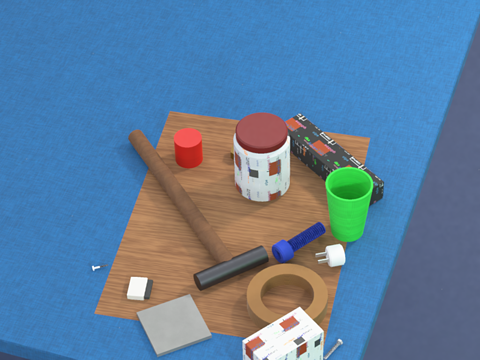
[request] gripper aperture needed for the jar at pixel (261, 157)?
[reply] The jar at pixel (261, 157): about 0.3 ft.
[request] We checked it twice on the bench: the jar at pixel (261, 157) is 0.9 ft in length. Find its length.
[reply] 0.9 ft end to end.
